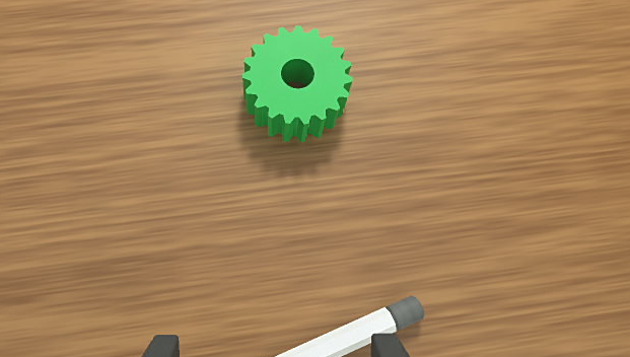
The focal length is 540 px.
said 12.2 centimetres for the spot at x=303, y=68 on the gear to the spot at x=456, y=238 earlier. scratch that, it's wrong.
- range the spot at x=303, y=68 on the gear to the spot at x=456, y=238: 9.6 centimetres
